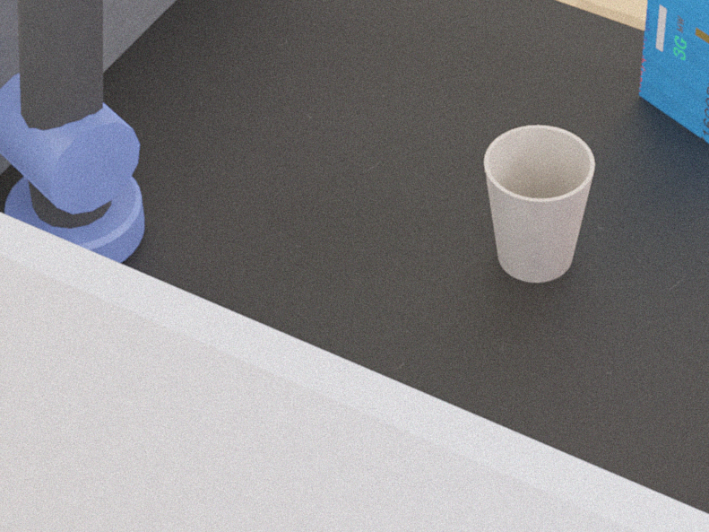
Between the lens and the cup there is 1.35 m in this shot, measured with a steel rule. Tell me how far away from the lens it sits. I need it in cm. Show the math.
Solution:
Distance = 135.0 cm (as stated)
So the depth is 135.0 cm.
